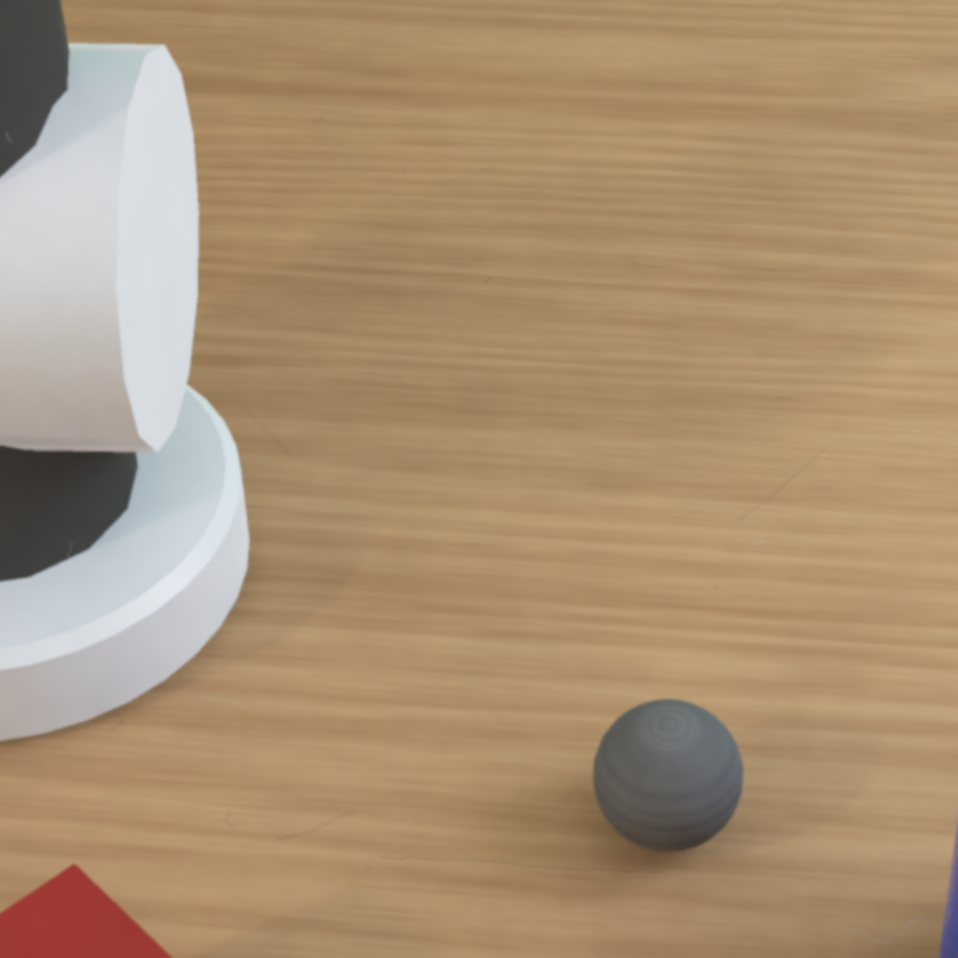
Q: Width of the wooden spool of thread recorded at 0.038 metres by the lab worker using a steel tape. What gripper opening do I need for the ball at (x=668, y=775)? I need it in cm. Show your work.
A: Distance from the camera ~ 63.2 cm
Endpoints: (593, 775), (743, 775)
Apparent size = 743 - 593 = 150 px
Focal length ~ 2430 px
True size = distance from the camera * apparent size / focal length = 63.2 * 150 / 2430 = 3.9 cm
